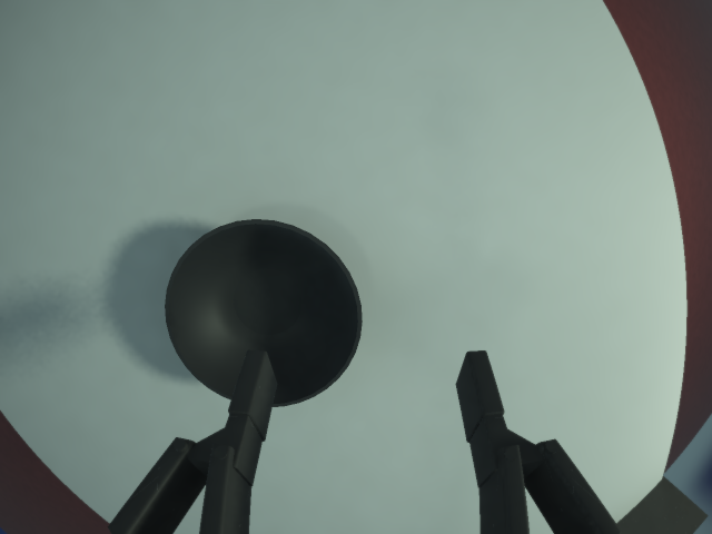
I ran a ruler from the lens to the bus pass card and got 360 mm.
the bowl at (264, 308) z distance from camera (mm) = 255
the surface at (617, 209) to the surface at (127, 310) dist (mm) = 517
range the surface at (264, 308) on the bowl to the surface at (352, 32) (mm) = 236
